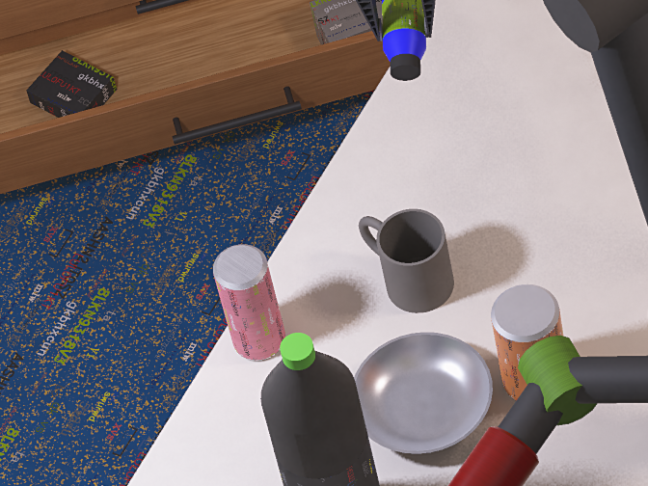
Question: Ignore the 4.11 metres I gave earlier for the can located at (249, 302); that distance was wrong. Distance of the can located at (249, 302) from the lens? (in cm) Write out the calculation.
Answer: True size ≈ 5.1 cm
Edge pixels: (224, 309), (275, 295)
Size in the image = √((275 − 224)² + (309 − 295)²) = 53 px
Focal length ≈ 3980 px
Distance = focal length × true size ÷ size in the image = 3980 × 5.1 ÷ 53 = 383.0 cm
